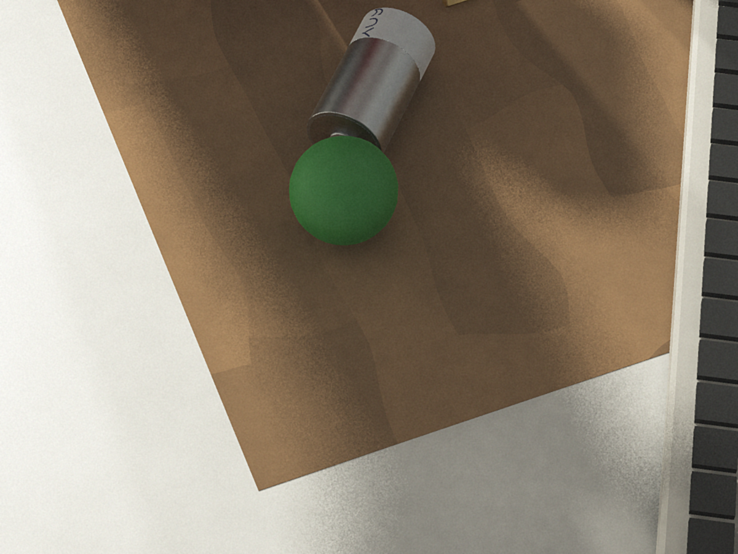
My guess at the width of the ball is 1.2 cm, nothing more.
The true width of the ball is 4.2 cm.
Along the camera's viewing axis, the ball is 75.4 cm out.
